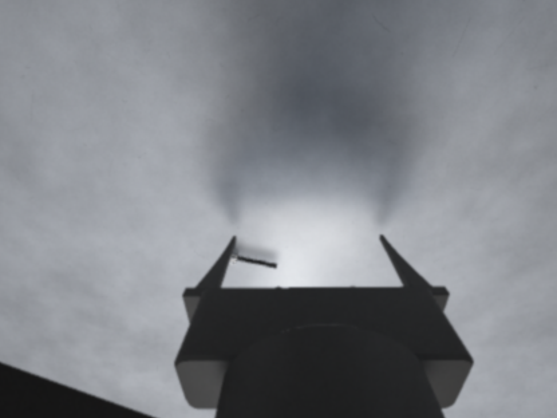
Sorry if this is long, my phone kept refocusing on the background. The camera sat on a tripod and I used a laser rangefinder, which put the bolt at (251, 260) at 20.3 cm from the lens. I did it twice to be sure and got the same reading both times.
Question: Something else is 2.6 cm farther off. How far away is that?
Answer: 22.9 cm

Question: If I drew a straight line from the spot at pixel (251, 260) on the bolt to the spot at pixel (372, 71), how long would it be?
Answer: 14.4 cm

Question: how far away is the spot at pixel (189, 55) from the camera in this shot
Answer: 15 cm

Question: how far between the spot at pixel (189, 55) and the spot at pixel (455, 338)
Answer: 17.8 cm

